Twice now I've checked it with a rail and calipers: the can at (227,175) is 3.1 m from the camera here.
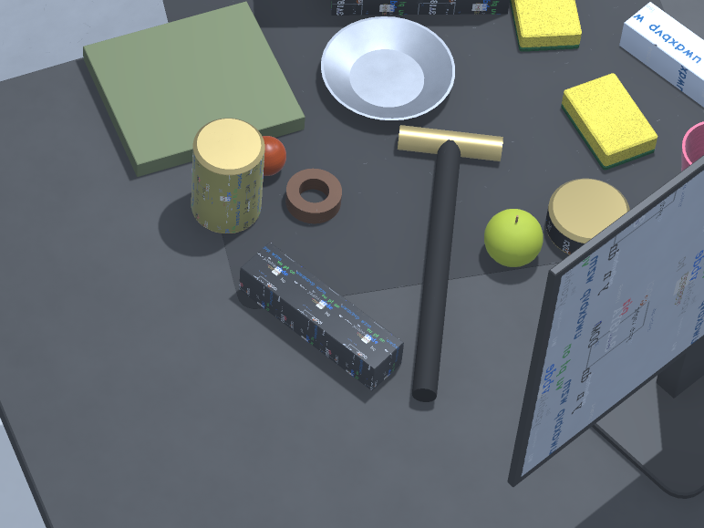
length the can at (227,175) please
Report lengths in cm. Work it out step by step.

Depth = 310.0 cm (your figure)
Opposite edges: (225, 233), (229, 118)
Span in pixels = √((229 - 225)² + (233 - 118)²) = 115 px
Focal length ≈ 2990 px
Actual span = depth · span in pixels / focal length = 310.0 · 115 / 2990 = 11.9 cm
